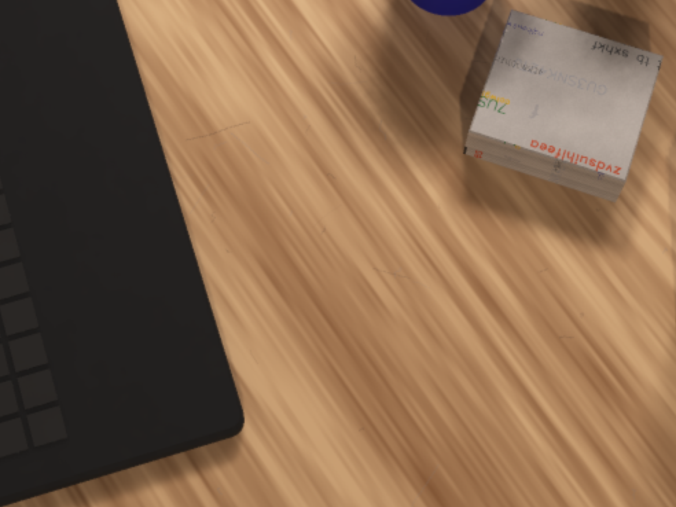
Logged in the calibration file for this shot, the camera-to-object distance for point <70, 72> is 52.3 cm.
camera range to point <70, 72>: 52.3 cm
